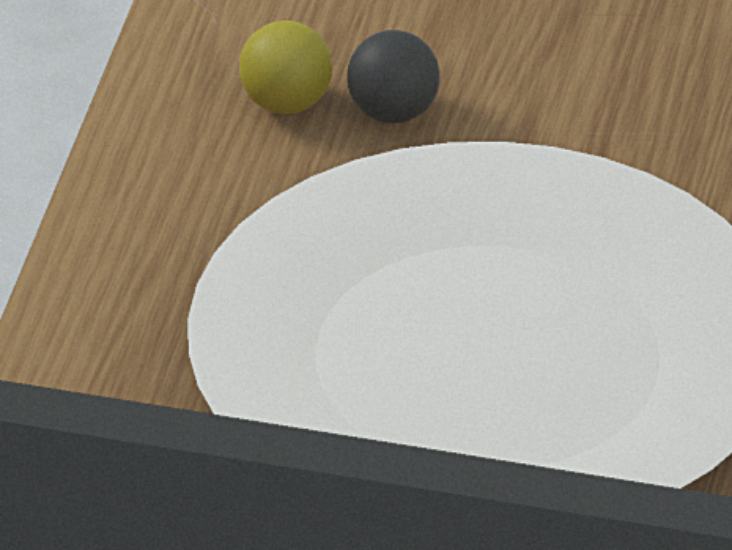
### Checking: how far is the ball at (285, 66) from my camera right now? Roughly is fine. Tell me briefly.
The ball at (285, 66) sits about 367 cm away.

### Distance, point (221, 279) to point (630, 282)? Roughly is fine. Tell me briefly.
17 cm

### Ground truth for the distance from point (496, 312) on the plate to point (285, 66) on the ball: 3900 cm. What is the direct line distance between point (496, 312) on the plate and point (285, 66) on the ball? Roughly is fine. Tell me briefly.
3900 cm can't be right. It looks like about 16 cm.

